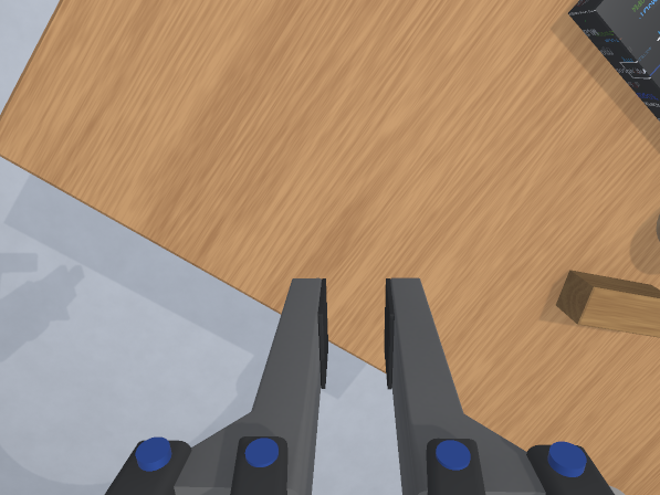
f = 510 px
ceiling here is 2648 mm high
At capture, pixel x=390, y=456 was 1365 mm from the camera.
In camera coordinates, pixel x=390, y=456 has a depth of 1365 mm.
